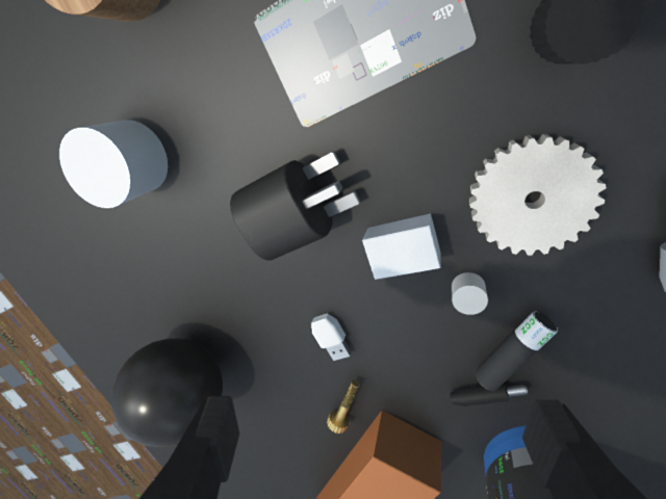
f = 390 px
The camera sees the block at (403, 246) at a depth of 192 millimetres.
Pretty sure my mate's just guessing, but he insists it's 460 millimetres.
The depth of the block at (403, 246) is 192 millimetres.
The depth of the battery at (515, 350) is 205 millimetres.
